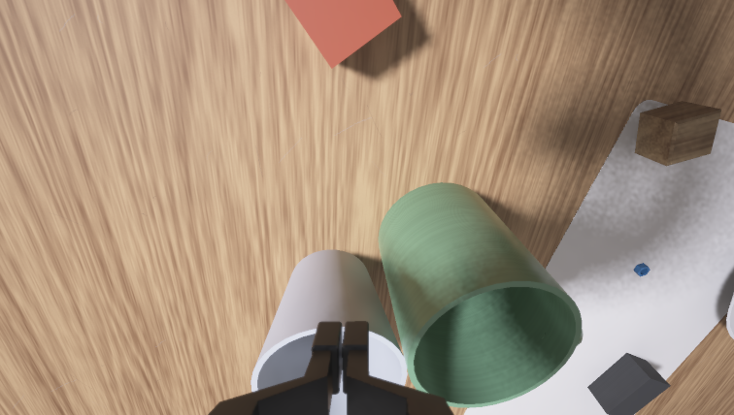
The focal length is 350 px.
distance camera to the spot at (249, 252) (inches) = 9
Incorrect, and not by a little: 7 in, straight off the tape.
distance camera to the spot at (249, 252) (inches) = 7
